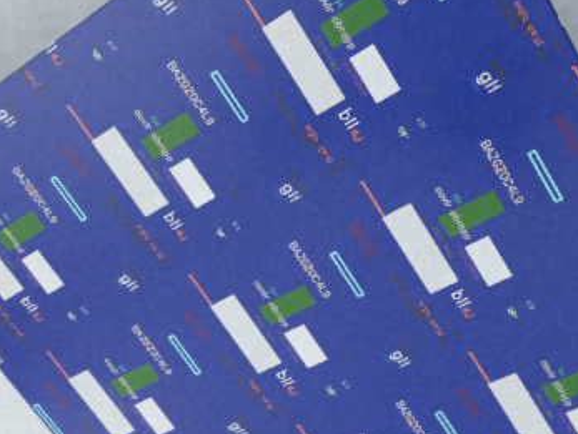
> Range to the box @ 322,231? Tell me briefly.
Around 197 mm.
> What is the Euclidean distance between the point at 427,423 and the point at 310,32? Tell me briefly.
Around 117 mm, point to point.
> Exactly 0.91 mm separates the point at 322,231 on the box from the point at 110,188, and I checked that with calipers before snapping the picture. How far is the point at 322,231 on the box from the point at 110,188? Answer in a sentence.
0.91 mm can't be right. It looks like about 61 mm.
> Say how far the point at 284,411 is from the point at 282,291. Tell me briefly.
Around 41 mm, point to point.
